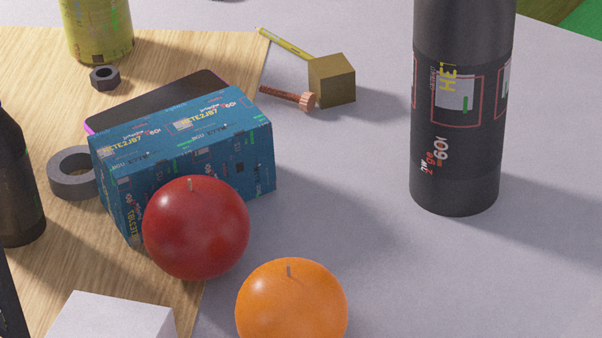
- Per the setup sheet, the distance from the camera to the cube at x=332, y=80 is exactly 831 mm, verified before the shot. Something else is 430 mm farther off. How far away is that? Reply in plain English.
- That would be 1261 mm.
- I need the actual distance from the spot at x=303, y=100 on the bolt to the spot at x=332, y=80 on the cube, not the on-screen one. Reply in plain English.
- Between the spot at x=303, y=100 on the bolt and the spot at x=332, y=80 on the cube, the distance is 28 mm.
